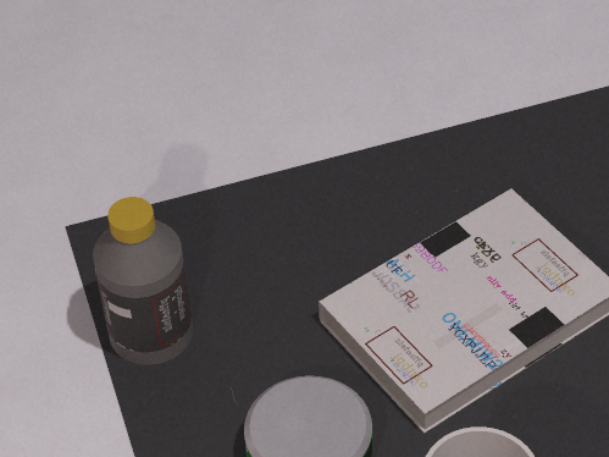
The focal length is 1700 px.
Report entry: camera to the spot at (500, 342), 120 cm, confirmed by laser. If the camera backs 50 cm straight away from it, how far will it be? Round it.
170 cm.
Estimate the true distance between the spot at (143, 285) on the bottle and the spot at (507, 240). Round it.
28 cm.
